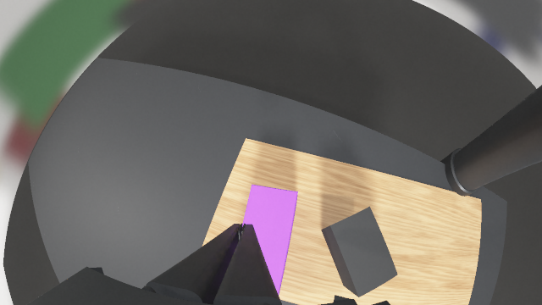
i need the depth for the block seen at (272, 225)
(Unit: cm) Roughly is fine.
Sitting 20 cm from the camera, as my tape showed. 20
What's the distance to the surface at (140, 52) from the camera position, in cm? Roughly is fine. 197
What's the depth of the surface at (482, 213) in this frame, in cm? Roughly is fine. 20
